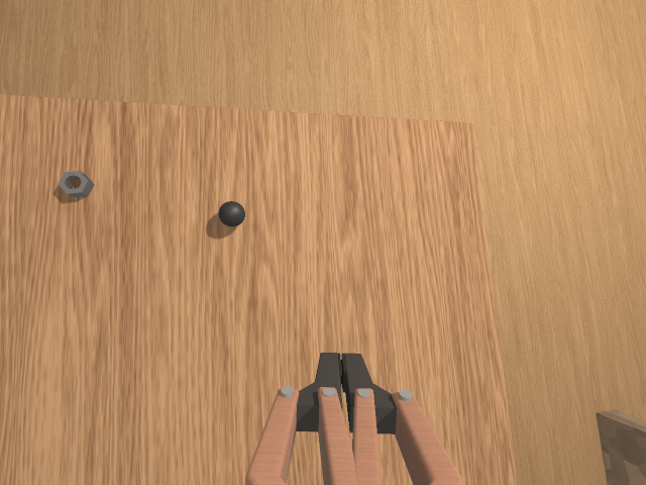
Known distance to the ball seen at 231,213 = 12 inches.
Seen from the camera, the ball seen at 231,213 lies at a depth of 12 inches.
